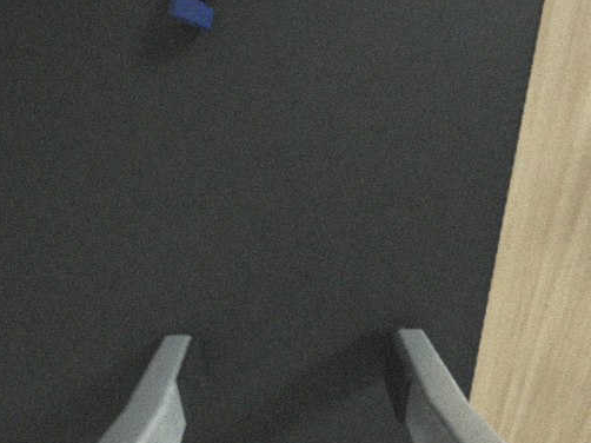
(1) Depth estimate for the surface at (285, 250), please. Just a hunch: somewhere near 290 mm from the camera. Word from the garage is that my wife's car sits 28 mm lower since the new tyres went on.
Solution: 103 mm
